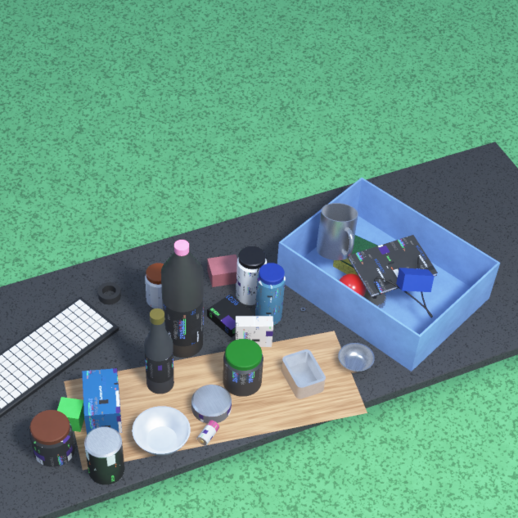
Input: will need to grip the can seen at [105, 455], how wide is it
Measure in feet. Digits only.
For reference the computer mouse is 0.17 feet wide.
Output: 0.2
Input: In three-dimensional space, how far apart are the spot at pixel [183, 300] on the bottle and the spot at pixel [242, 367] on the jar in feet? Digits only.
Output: 0.6
